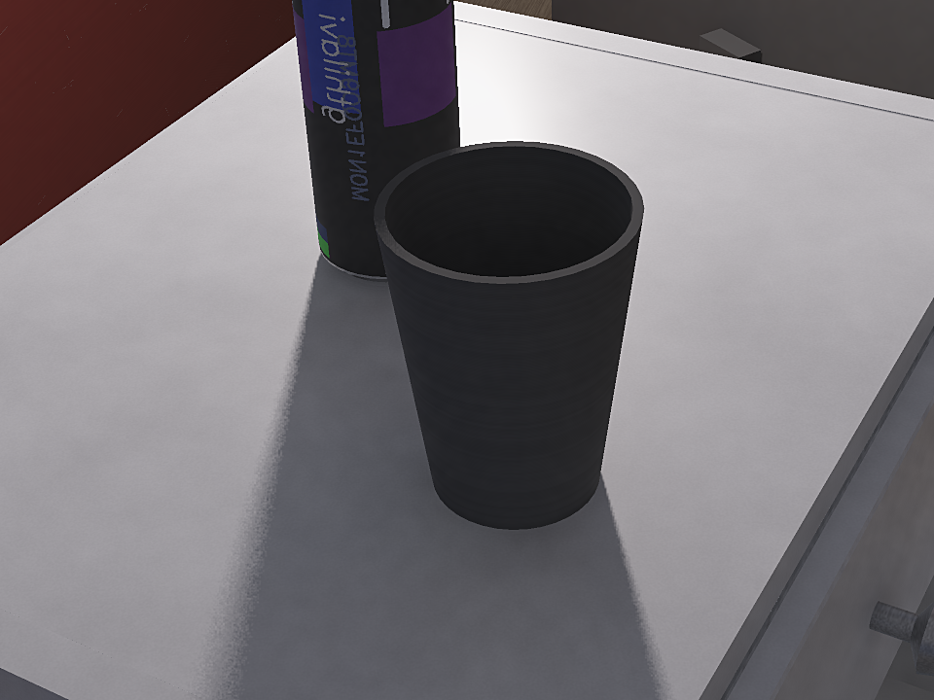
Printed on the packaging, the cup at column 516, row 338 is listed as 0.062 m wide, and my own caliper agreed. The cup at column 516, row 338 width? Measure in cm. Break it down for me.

True span: about 6.2 cm, as given
Answer: 6.2 cm
